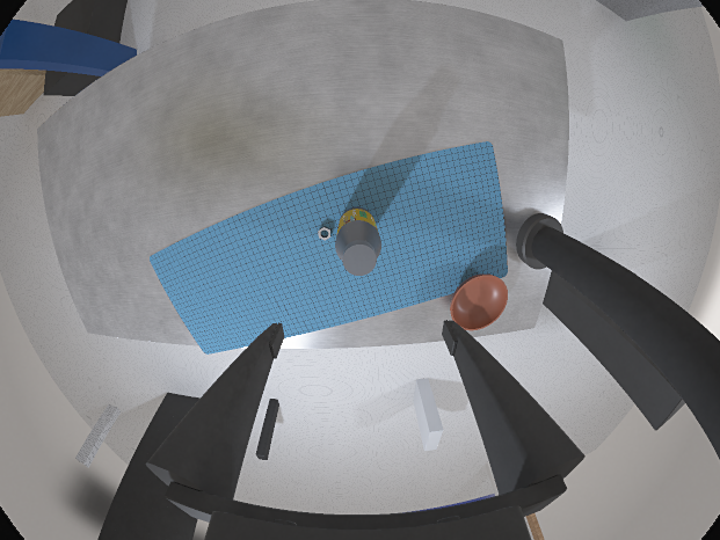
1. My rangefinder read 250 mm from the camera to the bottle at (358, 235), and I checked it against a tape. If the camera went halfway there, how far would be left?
Going by the figure you gave, it's 125 mm.
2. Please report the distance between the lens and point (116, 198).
It's 316 mm away.
